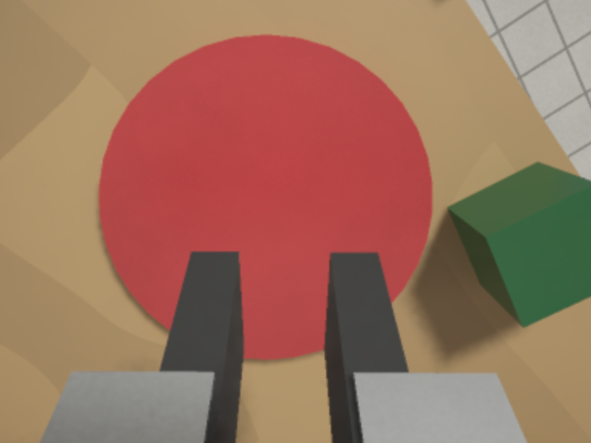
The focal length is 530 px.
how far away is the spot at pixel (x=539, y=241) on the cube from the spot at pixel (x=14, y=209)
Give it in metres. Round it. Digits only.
0.16
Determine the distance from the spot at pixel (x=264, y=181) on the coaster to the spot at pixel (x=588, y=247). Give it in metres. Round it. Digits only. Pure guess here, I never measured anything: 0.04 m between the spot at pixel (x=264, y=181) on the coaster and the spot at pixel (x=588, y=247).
0.09
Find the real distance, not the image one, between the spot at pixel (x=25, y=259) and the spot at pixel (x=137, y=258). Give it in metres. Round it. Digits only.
0.04
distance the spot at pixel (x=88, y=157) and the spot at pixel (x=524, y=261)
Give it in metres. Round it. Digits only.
0.13
